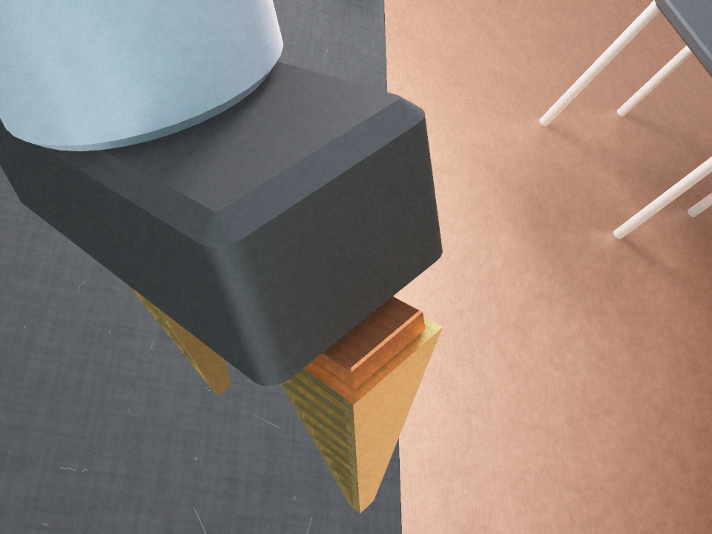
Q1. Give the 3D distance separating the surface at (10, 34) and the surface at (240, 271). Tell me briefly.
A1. It comes to 5.9 cm.

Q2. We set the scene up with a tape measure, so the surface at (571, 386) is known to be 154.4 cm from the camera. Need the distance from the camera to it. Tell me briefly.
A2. 154.4 cm, going by the figure you gave.

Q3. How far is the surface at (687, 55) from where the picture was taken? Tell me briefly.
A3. The camera is 204 cm from the surface at (687, 55).

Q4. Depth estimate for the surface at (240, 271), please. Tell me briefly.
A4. That's 11.9 cm.

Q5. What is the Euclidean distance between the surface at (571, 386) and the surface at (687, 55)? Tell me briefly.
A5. Straight line: 109.9 cm.

